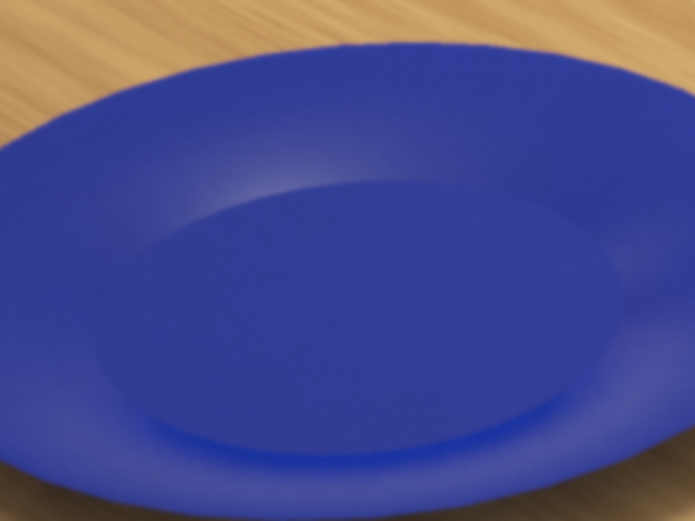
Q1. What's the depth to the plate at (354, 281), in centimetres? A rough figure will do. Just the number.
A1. 92

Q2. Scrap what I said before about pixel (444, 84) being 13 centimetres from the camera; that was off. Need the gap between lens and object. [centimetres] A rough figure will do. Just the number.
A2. 98

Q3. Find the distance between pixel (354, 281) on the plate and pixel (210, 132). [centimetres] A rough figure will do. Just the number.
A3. 6

